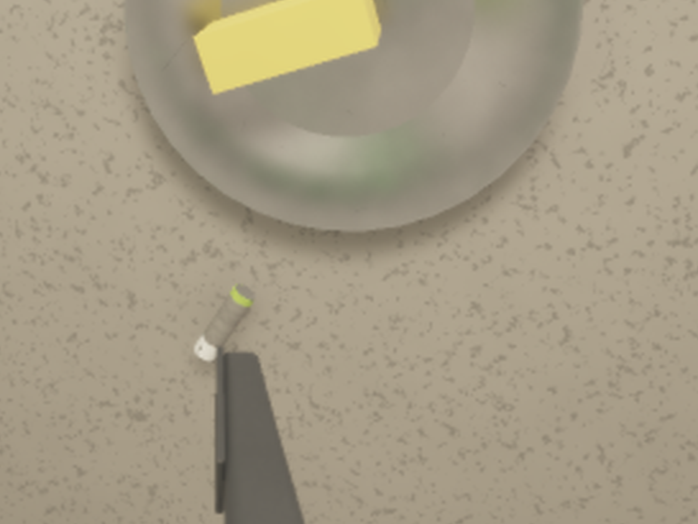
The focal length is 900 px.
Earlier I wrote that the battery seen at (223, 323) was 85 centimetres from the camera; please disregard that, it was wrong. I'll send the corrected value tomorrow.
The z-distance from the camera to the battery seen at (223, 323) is 52 centimetres.
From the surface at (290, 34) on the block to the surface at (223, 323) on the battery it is 18 centimetres.
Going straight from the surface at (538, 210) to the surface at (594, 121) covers 5 centimetres.
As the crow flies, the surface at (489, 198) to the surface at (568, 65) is 8 centimetres.
